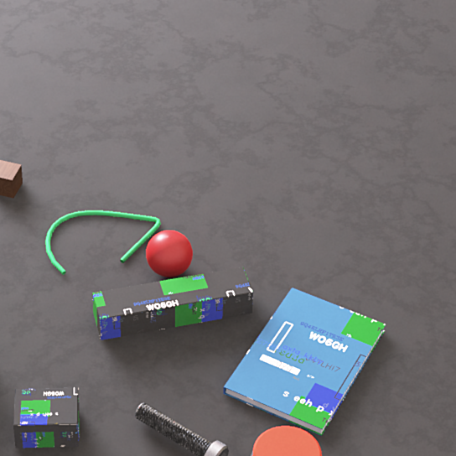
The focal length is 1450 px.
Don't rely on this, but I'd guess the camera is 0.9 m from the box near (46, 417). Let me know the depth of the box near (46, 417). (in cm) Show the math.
Real size ~ 7.0 cm
Edge pixels: (13, 418), (78, 417)
Size in the image = sqrt((78 - 13)**2 + (418 - 417)**2) = 65 px
Depth = focal length * real size / size in the image = 1450 * 7.0 / 65 = 156.2 cm
